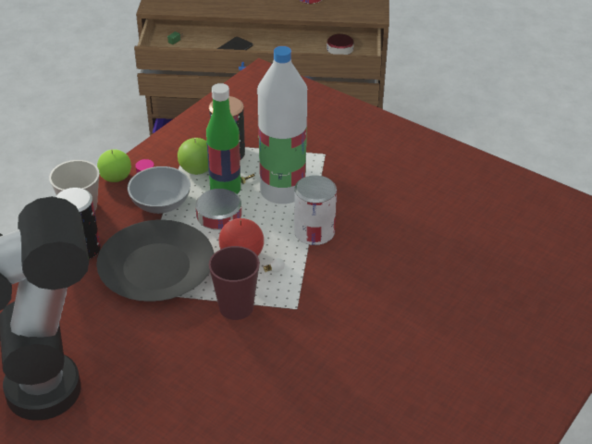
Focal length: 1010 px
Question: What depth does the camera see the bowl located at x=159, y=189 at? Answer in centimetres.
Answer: 193 centimeters

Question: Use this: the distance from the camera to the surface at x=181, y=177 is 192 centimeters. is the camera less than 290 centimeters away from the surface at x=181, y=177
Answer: yes

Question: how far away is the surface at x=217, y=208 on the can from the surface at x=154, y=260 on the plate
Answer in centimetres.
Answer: 15 centimeters

